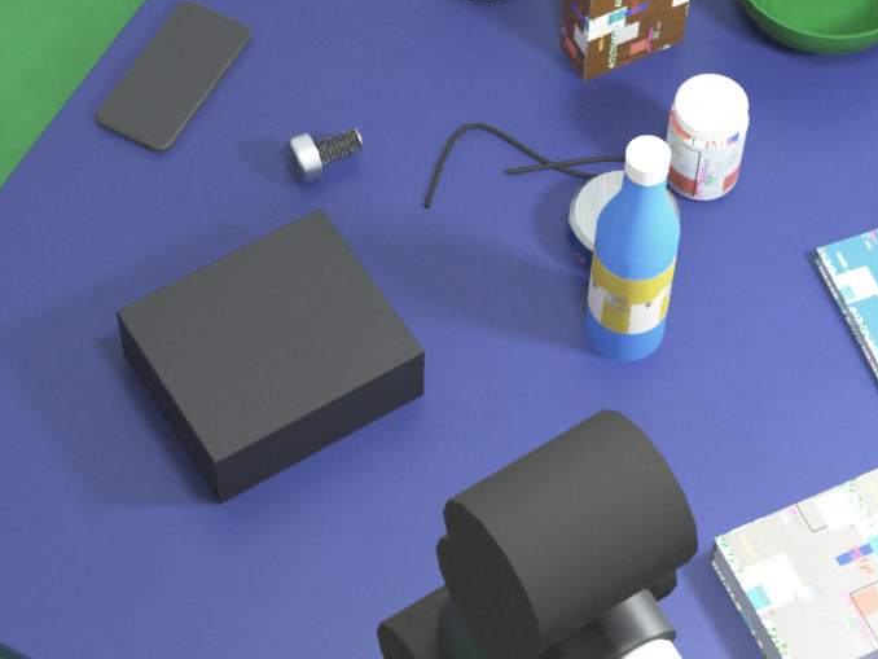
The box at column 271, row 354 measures 0.18 metres across.
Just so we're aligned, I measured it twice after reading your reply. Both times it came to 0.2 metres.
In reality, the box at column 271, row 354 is 0.2 metres wide.
